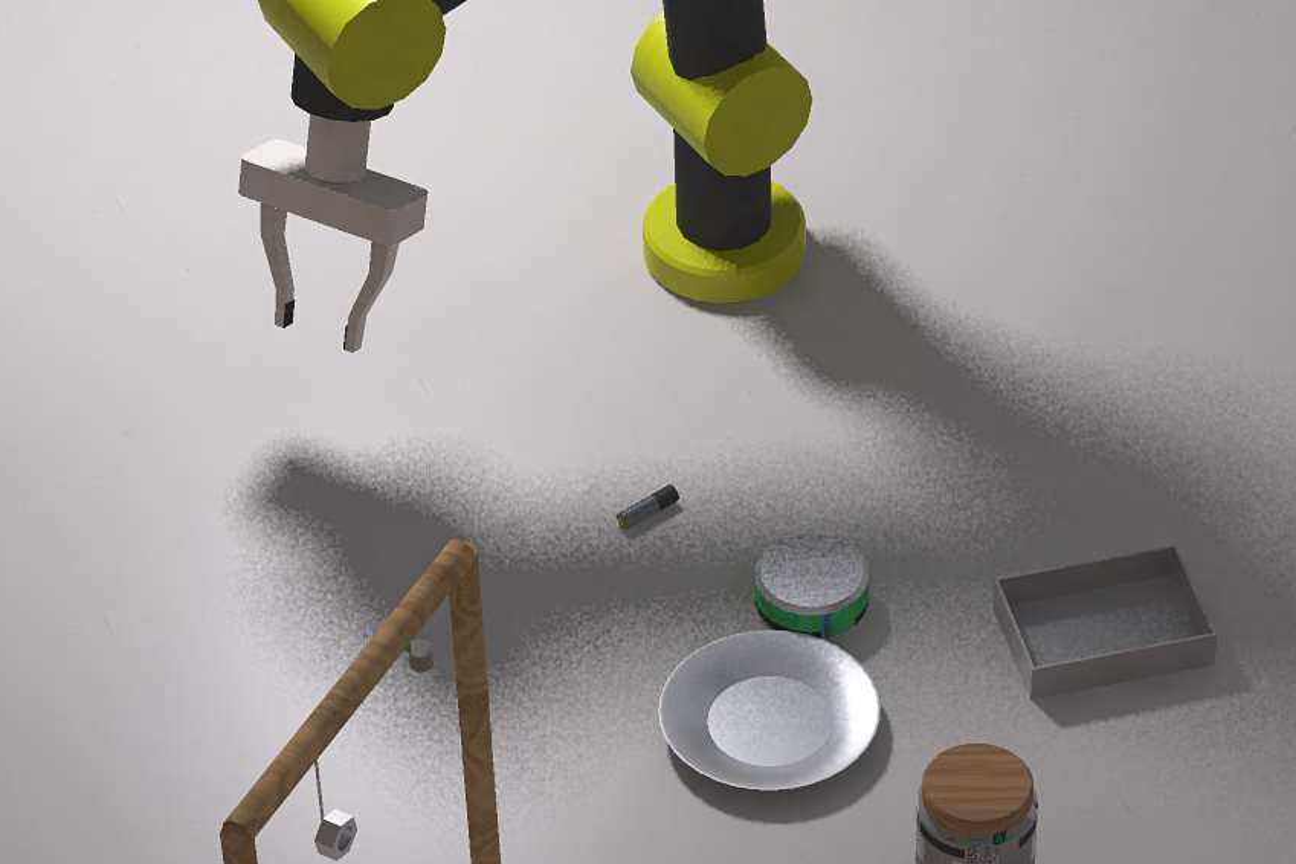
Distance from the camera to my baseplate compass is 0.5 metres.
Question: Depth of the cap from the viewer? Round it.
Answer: 2.9 metres

